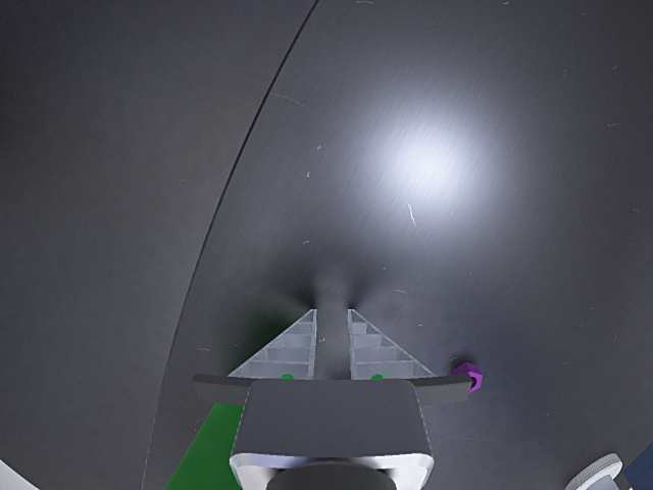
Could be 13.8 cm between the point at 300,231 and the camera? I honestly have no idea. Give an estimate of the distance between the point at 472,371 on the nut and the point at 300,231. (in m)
roughly 0.141 metres

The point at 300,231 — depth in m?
roughly 0.17 metres

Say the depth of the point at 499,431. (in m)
roughly 0.225 metres

